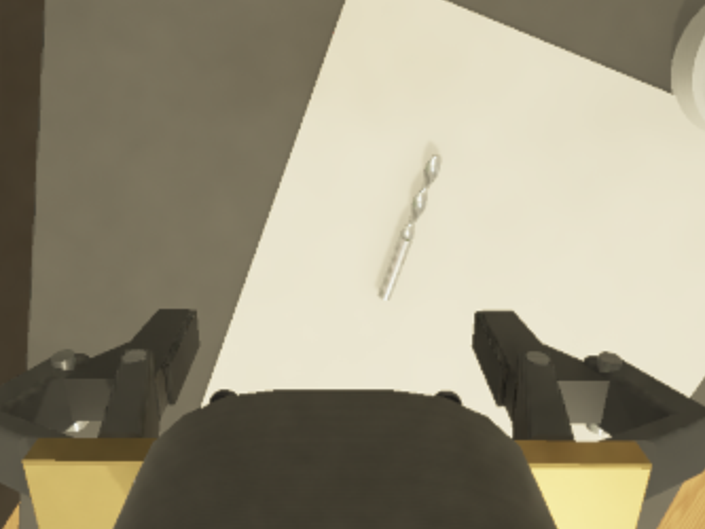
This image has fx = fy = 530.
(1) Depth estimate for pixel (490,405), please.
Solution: approximately 40.6 cm
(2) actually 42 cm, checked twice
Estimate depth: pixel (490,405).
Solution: 42 cm
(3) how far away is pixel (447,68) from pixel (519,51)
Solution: approximately 4.4 cm
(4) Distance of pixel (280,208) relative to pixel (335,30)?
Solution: approximately 11.6 cm
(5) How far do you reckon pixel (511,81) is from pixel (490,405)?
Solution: approximately 24 cm
